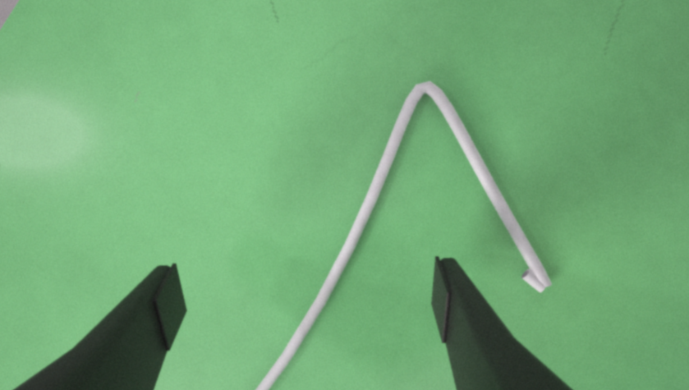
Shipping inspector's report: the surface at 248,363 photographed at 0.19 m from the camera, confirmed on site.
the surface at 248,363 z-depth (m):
0.19
